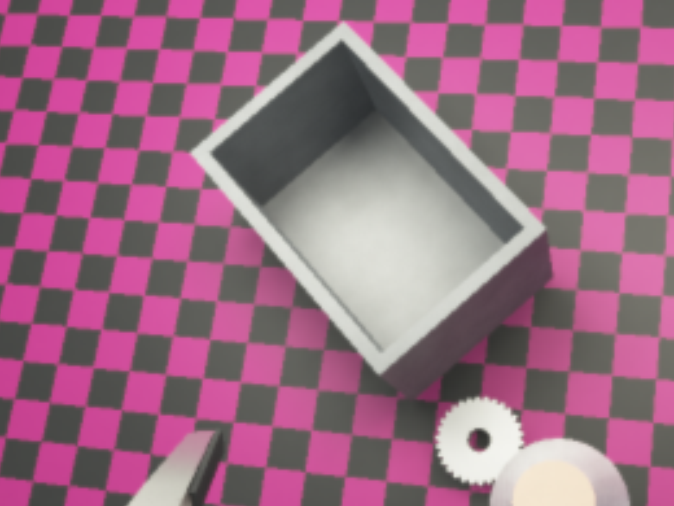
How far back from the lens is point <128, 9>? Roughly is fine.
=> 68 centimetres
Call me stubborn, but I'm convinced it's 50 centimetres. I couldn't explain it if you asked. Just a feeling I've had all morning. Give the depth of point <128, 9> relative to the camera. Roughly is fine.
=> 68 centimetres
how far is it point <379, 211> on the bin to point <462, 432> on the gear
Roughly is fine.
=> 15 centimetres
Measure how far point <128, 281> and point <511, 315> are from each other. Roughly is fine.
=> 25 centimetres
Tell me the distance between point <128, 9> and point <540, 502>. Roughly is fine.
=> 50 centimetres
